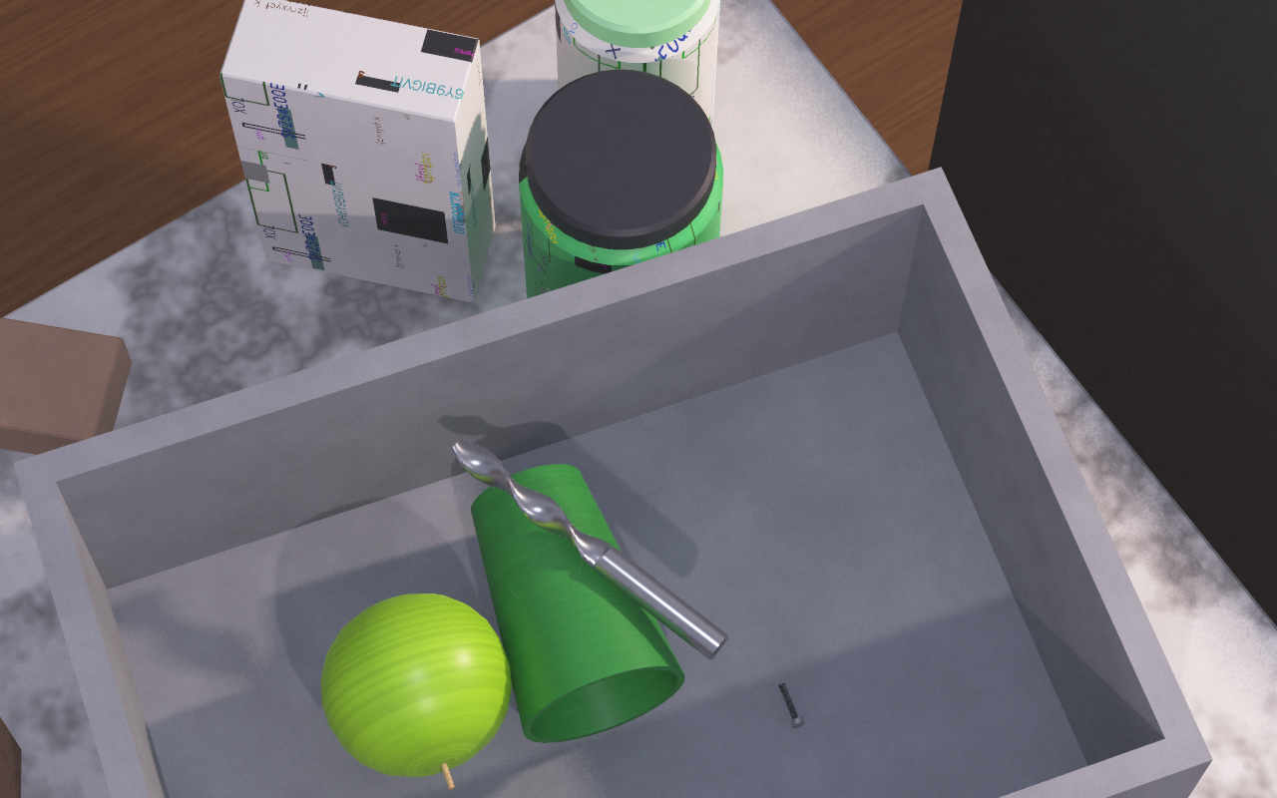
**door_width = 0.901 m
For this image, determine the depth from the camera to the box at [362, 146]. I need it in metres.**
1.128 m from the camera.

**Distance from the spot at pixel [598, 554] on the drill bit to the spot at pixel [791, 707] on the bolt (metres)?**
I get 0.11 m.

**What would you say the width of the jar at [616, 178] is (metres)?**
Probably around 0.081 m.

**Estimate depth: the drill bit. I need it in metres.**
The drill bit sits about 1.115 m away.

